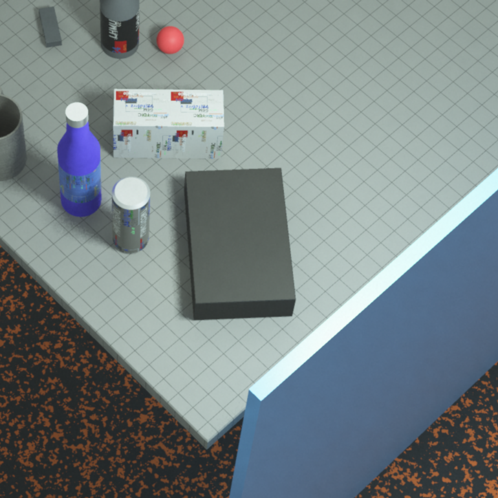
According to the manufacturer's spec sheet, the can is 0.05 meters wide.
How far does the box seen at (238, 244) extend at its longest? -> about 0.22 meters
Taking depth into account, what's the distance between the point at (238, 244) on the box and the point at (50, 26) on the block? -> about 0.49 meters
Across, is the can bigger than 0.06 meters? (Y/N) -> N
